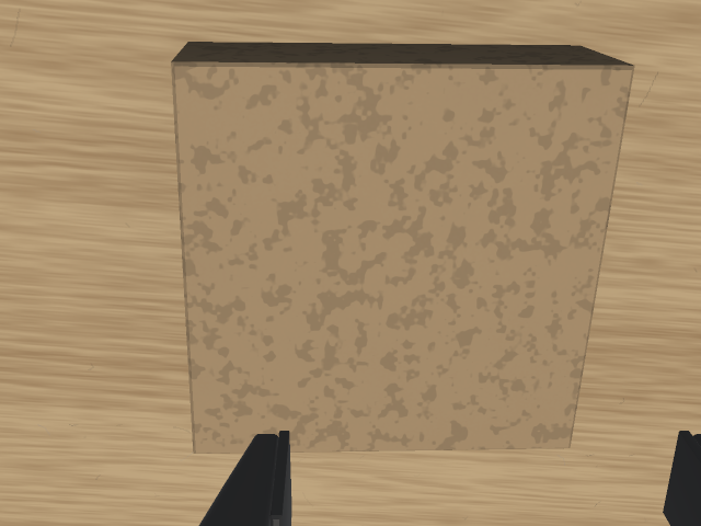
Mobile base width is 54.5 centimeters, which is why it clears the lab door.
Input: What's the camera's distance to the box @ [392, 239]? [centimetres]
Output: approximately 17.5 cm
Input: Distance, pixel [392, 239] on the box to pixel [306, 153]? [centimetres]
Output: approximately 2.8 cm
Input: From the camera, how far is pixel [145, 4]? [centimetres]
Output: approximately 18.3 cm
